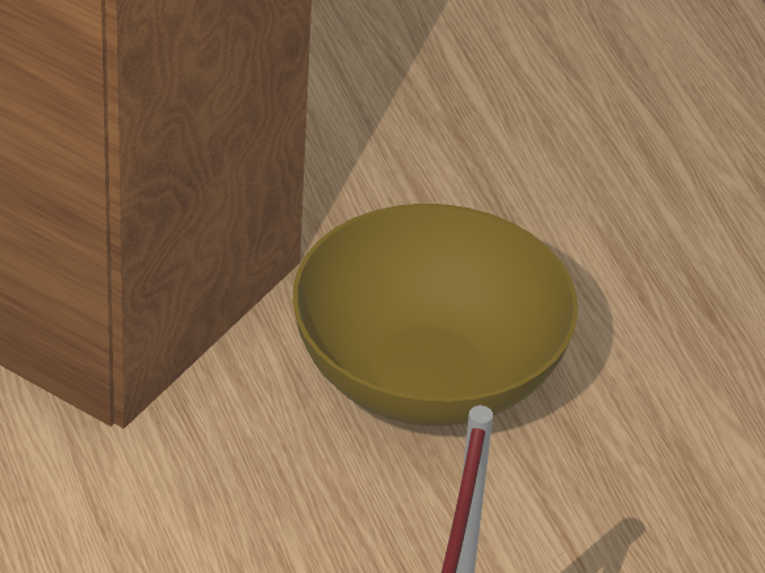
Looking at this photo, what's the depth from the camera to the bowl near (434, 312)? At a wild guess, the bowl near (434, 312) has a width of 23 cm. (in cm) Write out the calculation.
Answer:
Physical span ≈ 17.6 cm
Opposite edges: (295, 314), (576, 314)
Span in the image = 576 − 295 = 281 px
Focal length ≈ 2860 px
Distance = focal length × physical span / span in the image = 2860 × 17.6 / 281 = 179.1 cm
